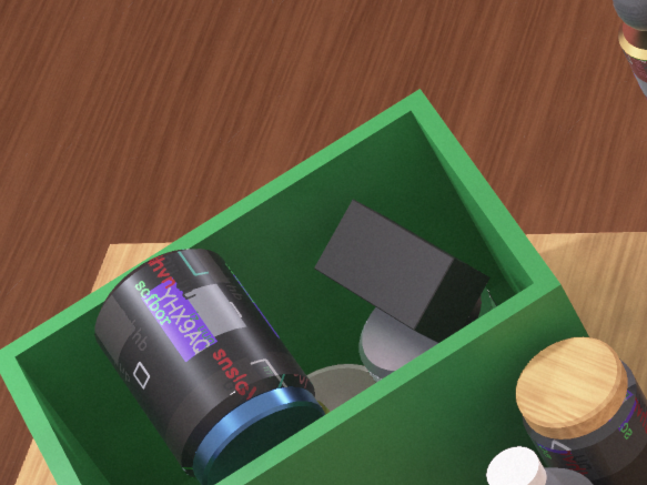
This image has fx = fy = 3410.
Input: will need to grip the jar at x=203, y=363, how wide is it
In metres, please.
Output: 0.09 m
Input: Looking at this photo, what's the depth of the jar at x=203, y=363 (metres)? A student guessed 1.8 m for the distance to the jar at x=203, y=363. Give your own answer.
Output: 1.92 m
